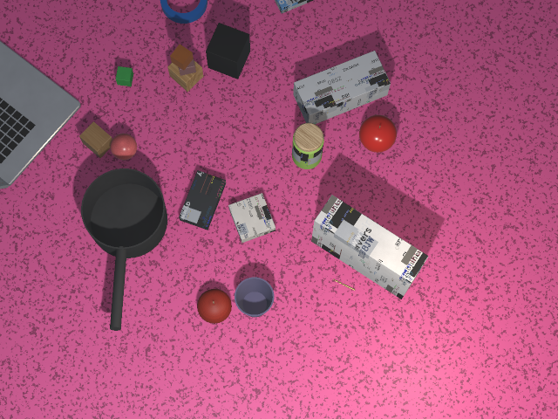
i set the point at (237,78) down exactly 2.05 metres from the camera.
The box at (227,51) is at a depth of 1.99 metres.
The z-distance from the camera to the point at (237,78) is 2.05 metres.
